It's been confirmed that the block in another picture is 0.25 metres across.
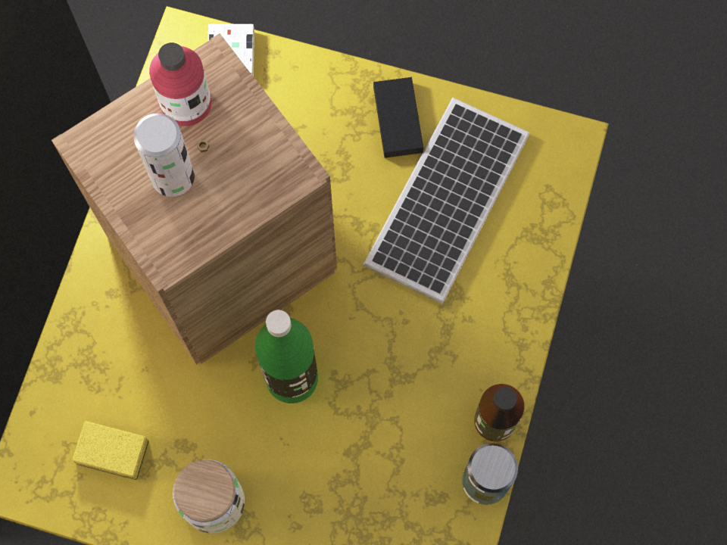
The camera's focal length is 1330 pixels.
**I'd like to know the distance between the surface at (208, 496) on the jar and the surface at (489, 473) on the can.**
~0.37 metres

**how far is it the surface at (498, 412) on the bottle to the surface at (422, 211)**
~0.36 metres

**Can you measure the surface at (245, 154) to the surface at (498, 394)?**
~0.46 metres

